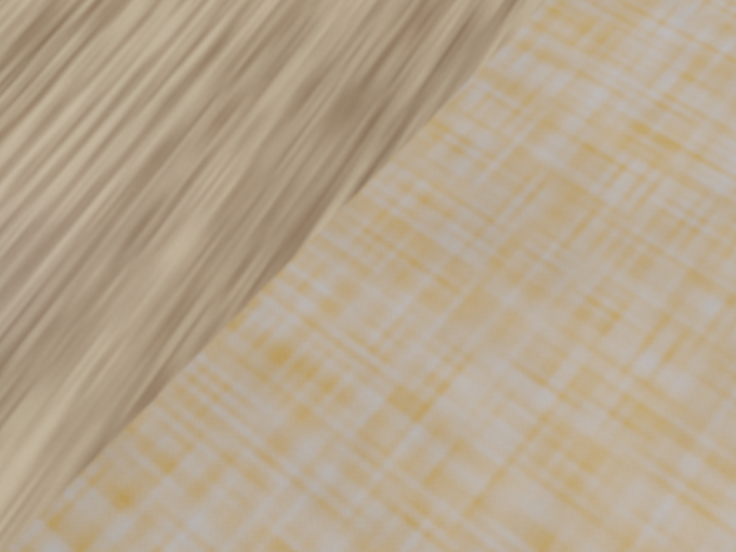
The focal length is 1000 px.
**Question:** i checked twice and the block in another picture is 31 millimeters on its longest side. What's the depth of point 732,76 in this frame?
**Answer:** 312 millimeters.

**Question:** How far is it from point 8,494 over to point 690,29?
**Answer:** 241 millimeters.

